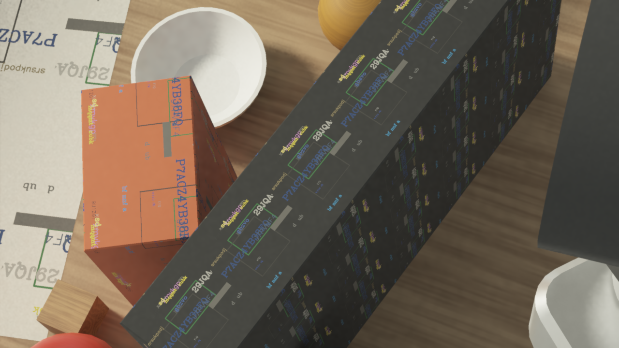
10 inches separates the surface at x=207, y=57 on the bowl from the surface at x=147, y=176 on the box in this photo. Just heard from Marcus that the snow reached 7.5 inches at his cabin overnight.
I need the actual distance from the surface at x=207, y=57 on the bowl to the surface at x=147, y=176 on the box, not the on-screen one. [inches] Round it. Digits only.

10

